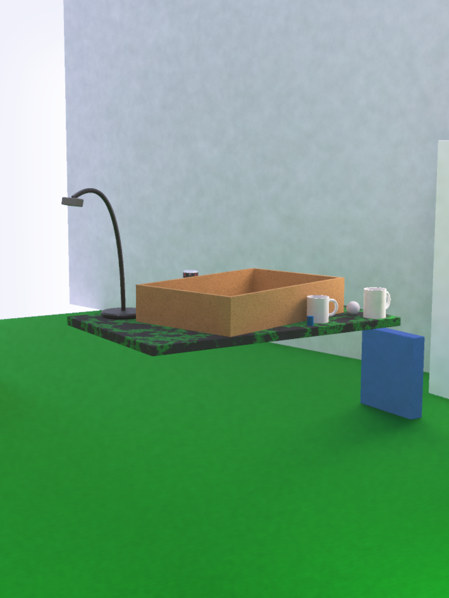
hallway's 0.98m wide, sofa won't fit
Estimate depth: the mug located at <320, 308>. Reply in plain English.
It's 3.26m away.

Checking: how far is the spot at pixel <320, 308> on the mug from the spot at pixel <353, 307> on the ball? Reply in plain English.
Roughly 0.2m.

